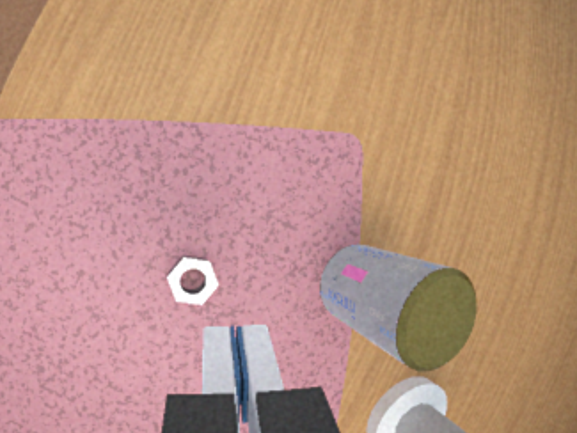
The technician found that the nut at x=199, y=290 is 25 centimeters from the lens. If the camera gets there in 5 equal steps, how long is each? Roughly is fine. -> 5 centimeters.
